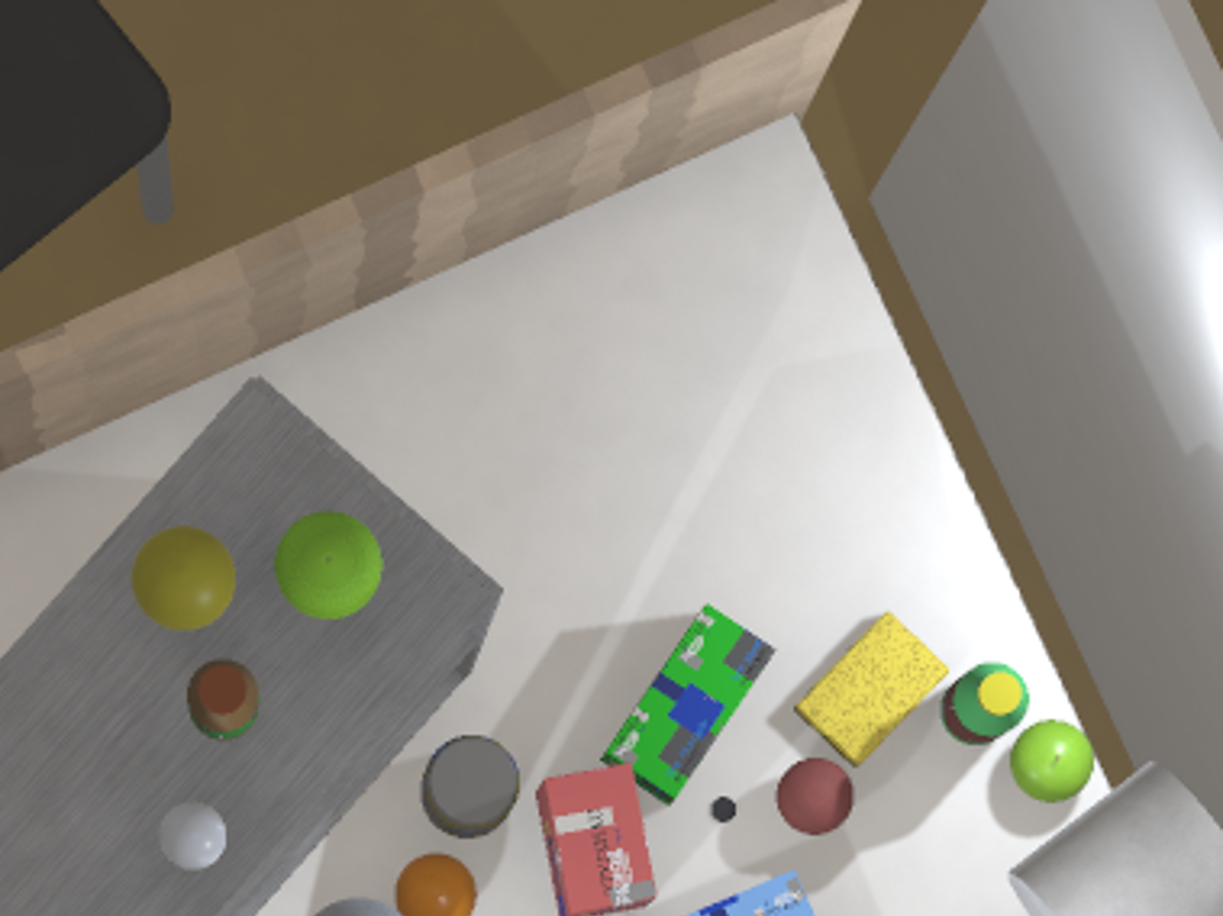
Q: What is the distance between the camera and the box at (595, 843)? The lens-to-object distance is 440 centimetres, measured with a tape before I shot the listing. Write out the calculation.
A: Distance ≈ 440.0 cm, as given
Answer: 440.0 cm
